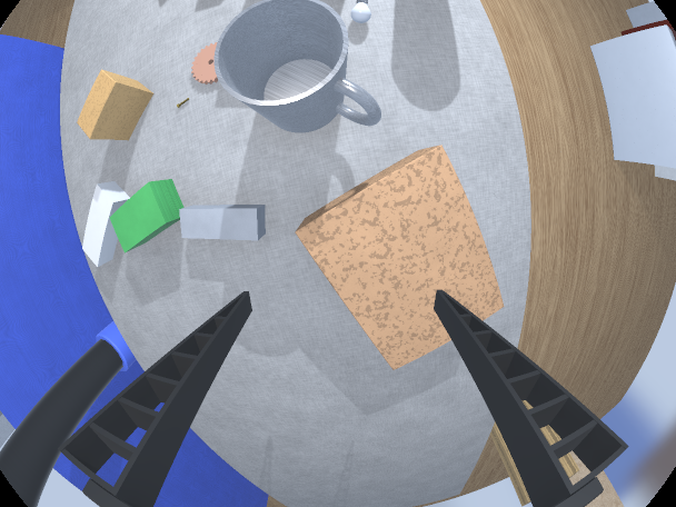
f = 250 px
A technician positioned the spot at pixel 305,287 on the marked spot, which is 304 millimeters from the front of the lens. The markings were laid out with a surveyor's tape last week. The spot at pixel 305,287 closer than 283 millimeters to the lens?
no

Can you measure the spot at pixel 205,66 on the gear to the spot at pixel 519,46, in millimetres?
1360 millimeters

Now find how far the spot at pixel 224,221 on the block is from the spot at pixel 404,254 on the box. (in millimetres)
186 millimeters

